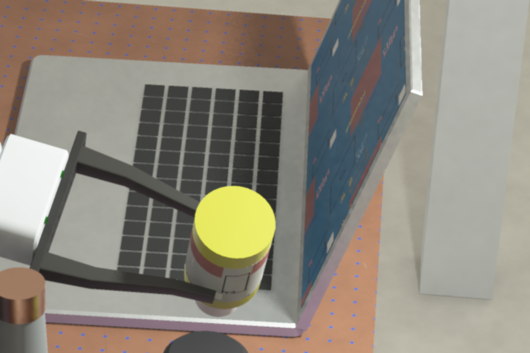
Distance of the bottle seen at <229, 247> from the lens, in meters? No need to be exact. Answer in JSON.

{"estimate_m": 1.4}

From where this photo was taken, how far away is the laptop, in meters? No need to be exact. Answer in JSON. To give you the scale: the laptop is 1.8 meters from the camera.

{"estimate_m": 1.8}

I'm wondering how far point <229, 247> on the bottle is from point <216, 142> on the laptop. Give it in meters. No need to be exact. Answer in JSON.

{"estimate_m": 0.4}

